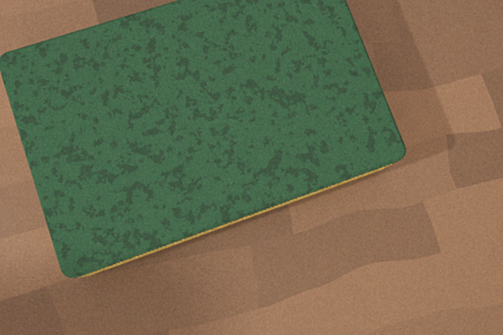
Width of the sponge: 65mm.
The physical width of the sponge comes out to 65mm.
